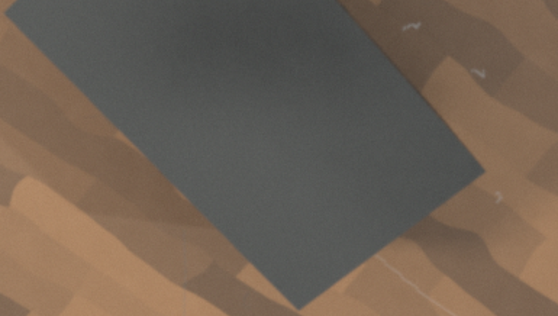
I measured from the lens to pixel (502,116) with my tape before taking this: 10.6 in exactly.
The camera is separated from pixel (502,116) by 10.6 in.
